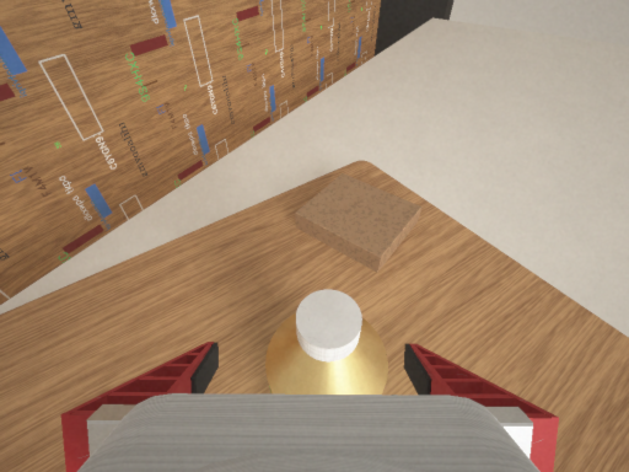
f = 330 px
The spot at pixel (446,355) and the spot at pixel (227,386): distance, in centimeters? 18.6 centimeters
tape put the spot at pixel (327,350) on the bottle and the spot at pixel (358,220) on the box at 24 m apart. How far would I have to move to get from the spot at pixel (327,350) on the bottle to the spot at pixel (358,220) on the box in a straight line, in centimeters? That 24 m doesn't fit this picture. I'd estimate 23.7 centimeters.
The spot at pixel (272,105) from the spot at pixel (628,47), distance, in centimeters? 93.8 centimeters
